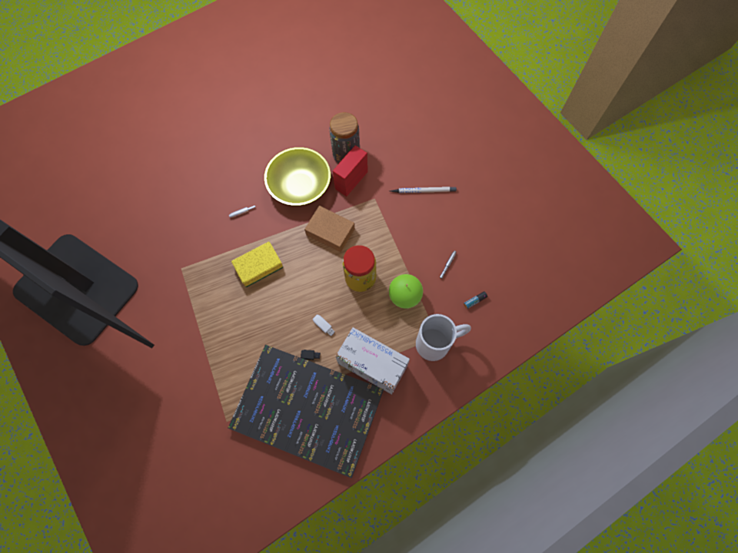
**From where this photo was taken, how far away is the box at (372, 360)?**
0.965 m from the camera.

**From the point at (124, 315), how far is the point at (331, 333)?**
It comes to 0.428 m.

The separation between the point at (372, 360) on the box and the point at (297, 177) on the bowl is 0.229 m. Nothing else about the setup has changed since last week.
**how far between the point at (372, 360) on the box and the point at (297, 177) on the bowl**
0.229 m, going by the figure you gave.

